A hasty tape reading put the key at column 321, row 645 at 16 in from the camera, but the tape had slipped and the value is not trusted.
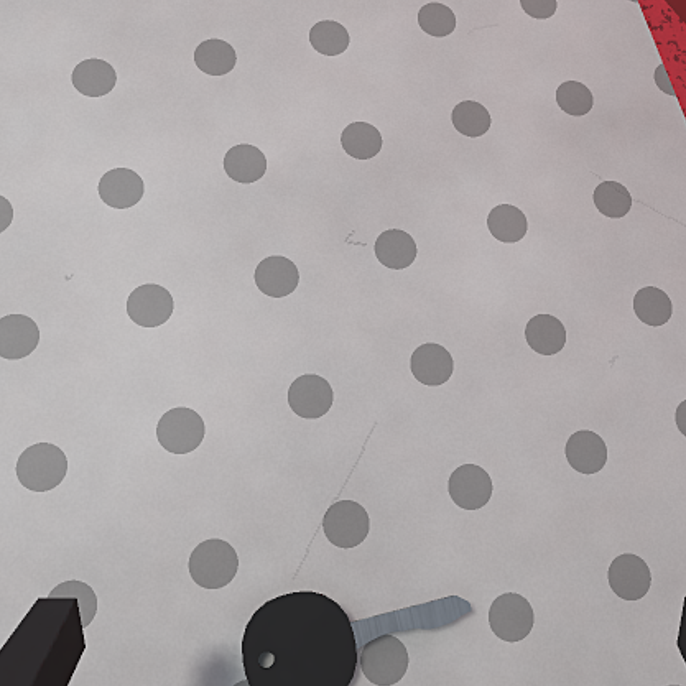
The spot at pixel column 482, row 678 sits 8 in from the camera.
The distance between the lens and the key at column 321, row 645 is 8 in.
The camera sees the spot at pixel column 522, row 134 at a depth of 10 in.
